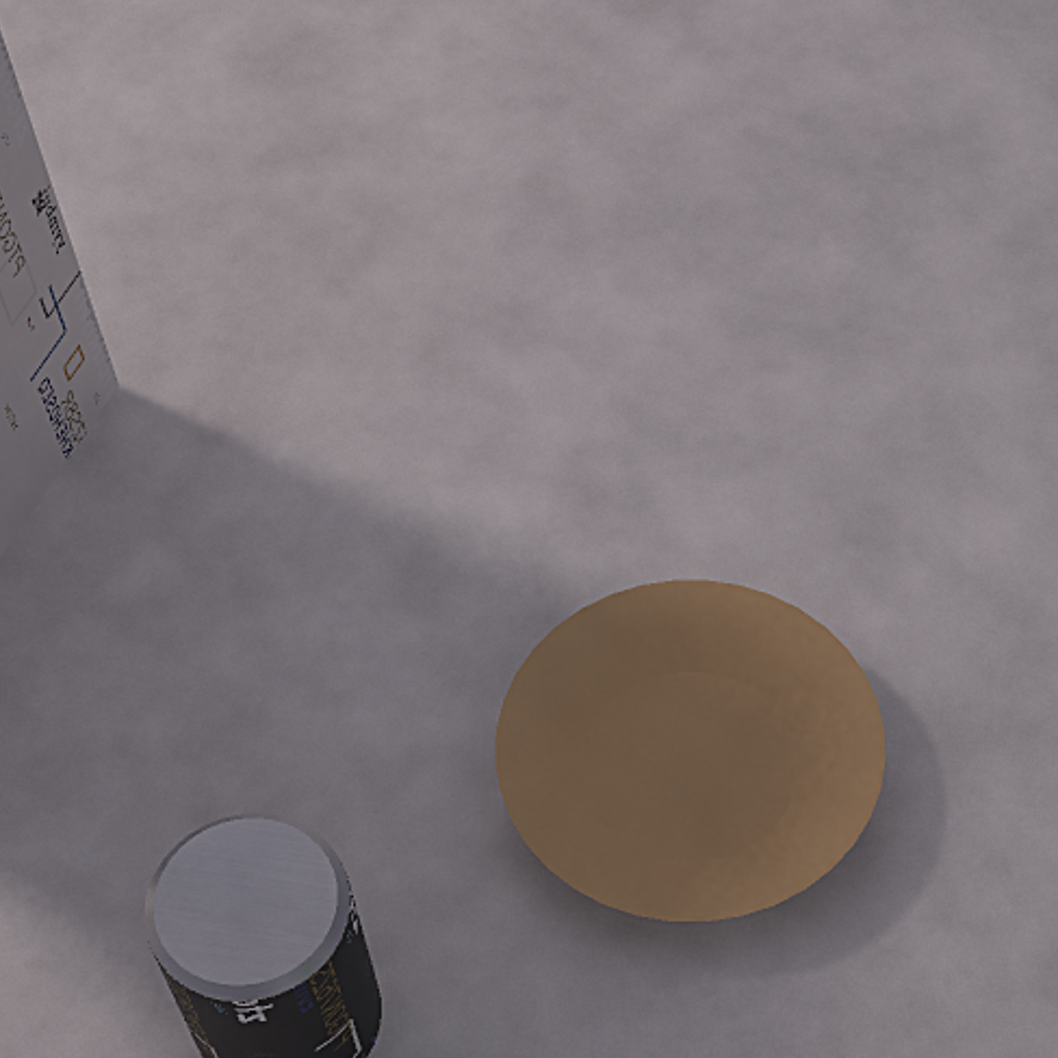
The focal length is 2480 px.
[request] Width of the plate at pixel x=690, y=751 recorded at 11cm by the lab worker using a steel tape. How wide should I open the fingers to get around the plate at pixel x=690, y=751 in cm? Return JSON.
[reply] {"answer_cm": 11}
